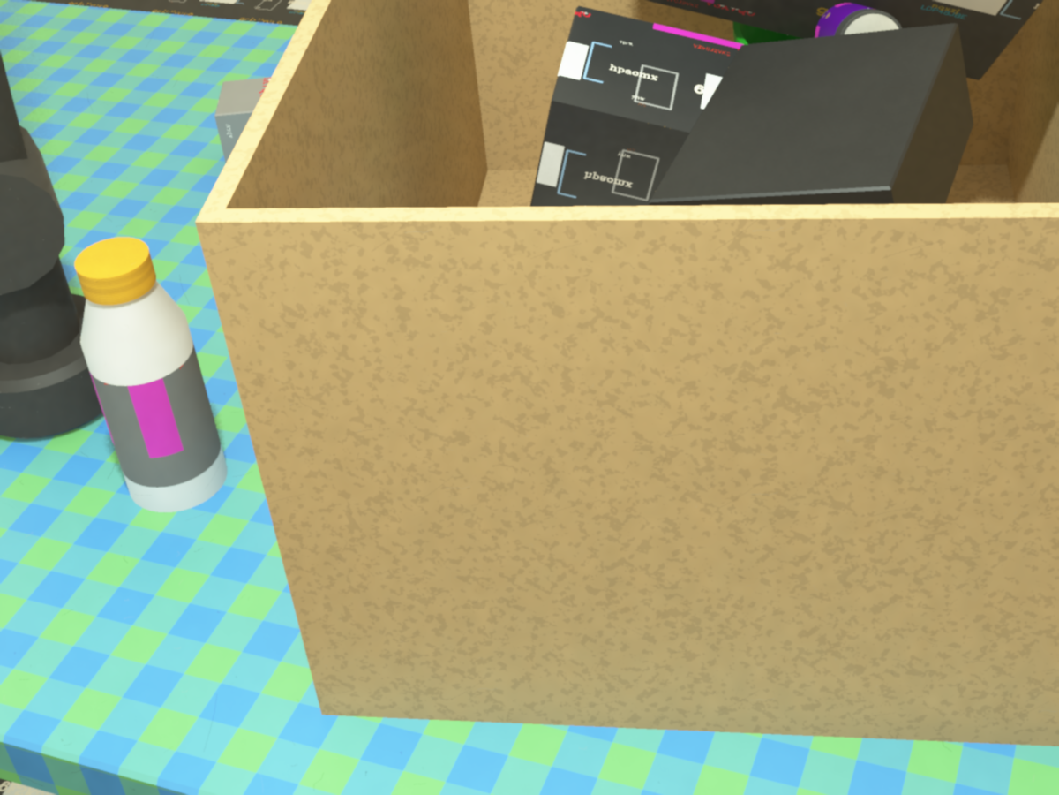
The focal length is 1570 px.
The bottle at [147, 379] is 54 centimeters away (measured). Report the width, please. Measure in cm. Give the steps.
Distance ≈ 54.0 cm (your figure)
Endpoints: (95, 390), (197, 358)
Apparent size = √((197 − 95)² + (390 − 358)²) = 107 px
Actual size = distance × apparent size ÷ focal length = 54.0 × 107 ÷ 1570 = 3.7 cm
